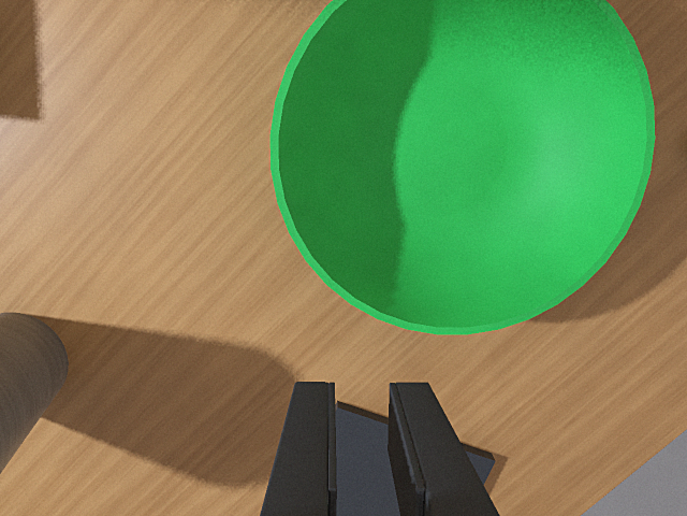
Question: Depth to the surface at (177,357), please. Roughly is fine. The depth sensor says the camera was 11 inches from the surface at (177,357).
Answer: 11 inches

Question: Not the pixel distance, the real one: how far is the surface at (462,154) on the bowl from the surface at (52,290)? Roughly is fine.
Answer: 8 inches

